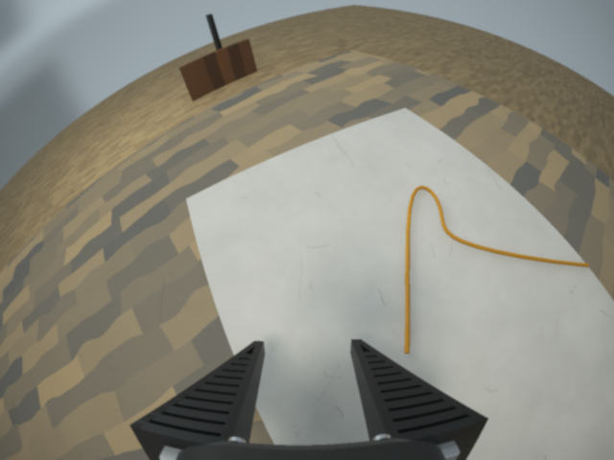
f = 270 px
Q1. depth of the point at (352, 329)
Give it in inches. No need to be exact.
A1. Maybe 6 inches.

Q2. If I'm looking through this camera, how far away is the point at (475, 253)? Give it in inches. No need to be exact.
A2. Roughly 6 inches from the viewpoint.

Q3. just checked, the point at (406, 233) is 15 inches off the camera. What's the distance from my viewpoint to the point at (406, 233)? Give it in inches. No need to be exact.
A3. It's 15 inches, as stated.

